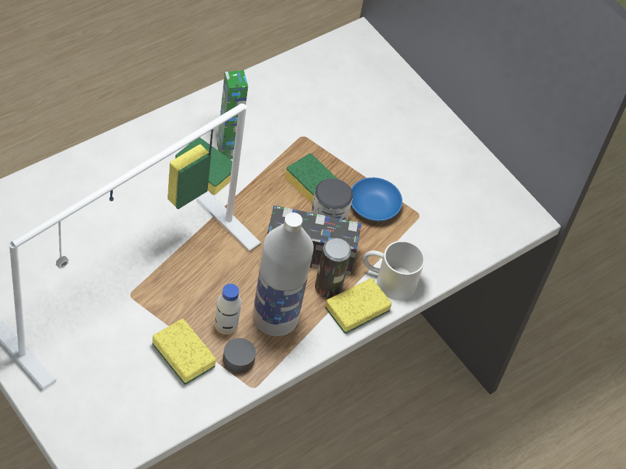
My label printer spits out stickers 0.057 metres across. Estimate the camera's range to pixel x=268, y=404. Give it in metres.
3.36
